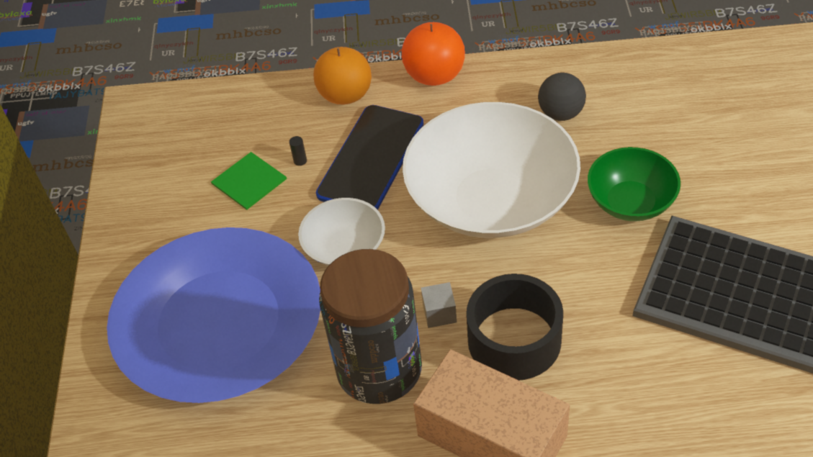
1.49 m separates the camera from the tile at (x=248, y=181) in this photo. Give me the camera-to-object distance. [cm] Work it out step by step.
Depth ≈ 149.0 cm (your figure)
There's nothing to calculate: the depth is 149.0 cm.
